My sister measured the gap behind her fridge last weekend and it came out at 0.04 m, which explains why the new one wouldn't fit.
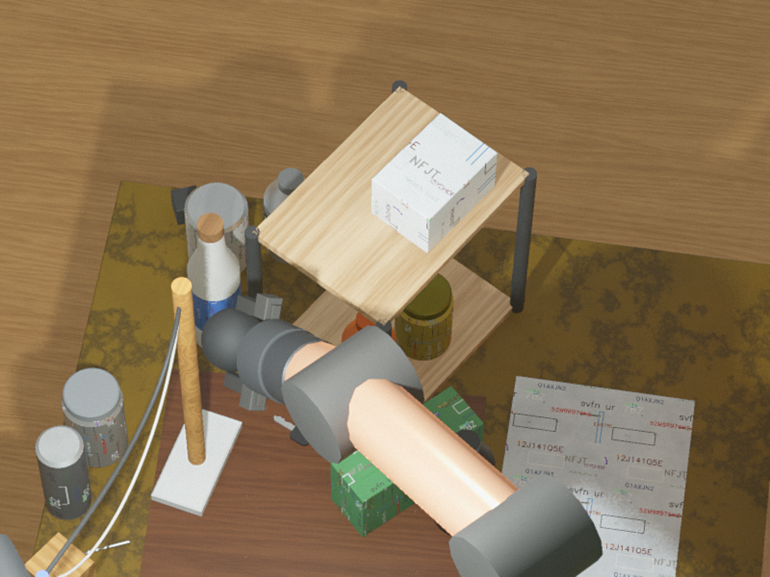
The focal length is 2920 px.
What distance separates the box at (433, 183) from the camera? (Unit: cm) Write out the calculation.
Real size ~ 13.4 cm
Opposite edges: (390, 225), (477, 138)
Size in the image = sqrt((477 - 390)**2 + (225 - 138)**2) = 123 px
Depth = focal length * real size / size in the image = 2920 * 13.4 / 123 = 318.1 cm
